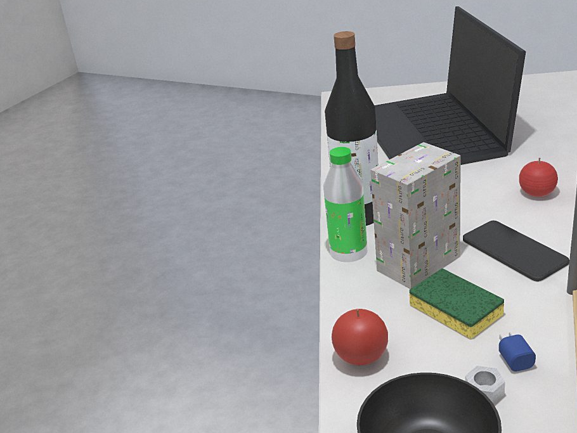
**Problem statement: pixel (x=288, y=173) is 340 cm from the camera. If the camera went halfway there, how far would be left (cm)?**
That would be 170 cm.

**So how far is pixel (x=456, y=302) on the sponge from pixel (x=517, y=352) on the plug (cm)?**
Straight line: 11.4 cm.

